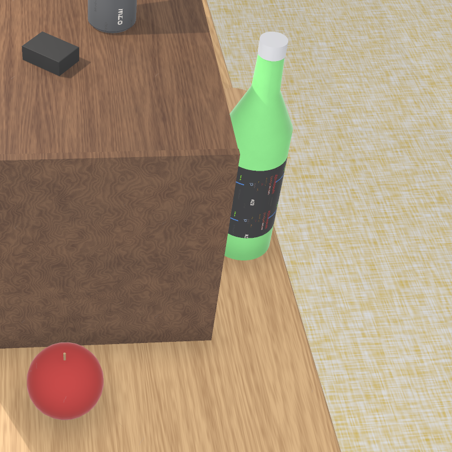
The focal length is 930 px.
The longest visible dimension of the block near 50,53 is 2 inches.
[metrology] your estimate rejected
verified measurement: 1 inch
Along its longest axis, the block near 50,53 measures 1 inch.
